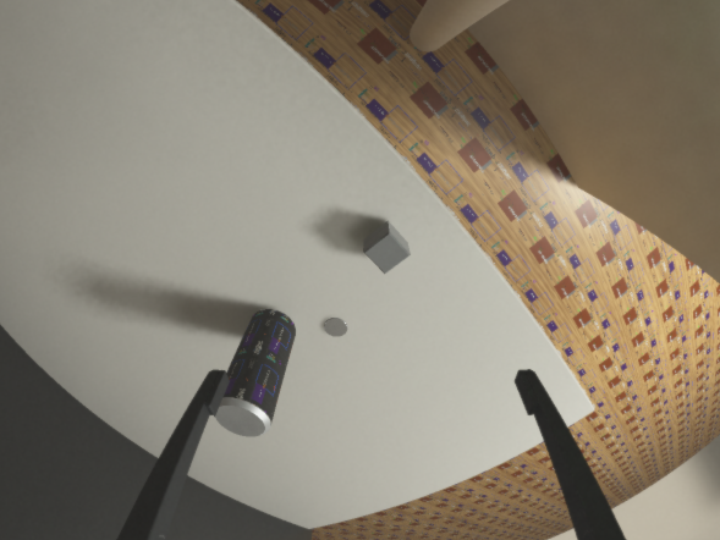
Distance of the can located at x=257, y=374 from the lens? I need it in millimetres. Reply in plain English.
The camera sees the can located at x=257, y=374 at a depth of 273 millimetres.
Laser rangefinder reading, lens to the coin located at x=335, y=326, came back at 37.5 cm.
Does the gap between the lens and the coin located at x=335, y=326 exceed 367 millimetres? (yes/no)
yes
